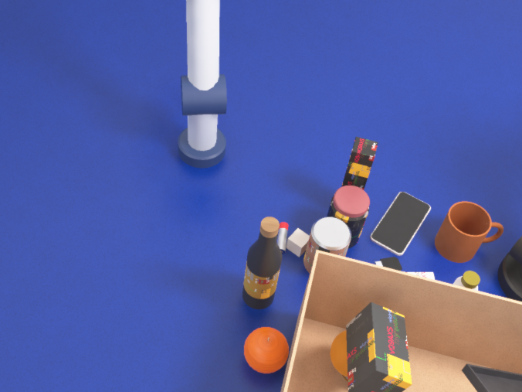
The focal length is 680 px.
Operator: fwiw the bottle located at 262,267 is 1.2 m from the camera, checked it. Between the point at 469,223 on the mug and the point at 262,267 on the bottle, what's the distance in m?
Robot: 0.499 m
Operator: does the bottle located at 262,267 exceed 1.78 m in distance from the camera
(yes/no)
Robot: No
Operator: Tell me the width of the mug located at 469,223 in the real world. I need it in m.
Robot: 0.126 m
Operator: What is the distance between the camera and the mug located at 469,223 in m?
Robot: 1.427 m
